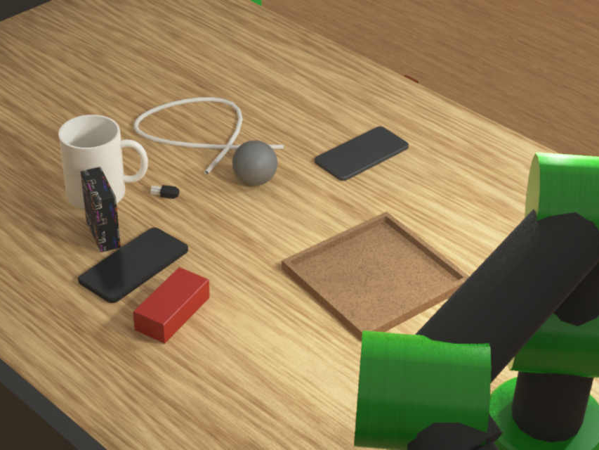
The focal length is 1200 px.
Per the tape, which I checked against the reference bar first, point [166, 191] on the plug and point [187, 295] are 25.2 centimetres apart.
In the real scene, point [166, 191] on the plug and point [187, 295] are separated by 25.2 centimetres, point to point.
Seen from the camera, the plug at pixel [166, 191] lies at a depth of 173.4 centimetres.
